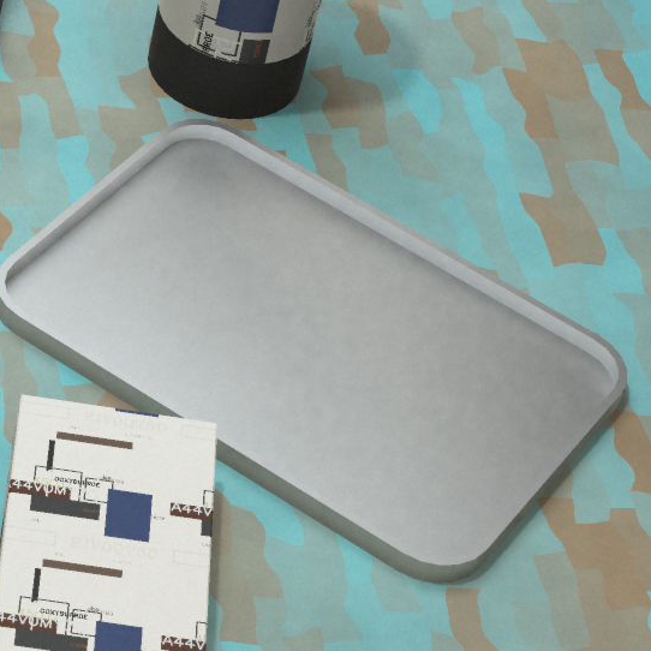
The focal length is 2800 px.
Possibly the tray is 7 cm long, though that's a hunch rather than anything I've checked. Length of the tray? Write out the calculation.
Depth ≈ 141.6 cm
Endpoints: (82, 195), (549, 484)
Span in the image = √((549 − 82)² + (484 − 195)²) = 549 px
Real span = depth × span in the image ÷ focal length = 141.6 × 549 ÷ 2800 = 27.8 cm
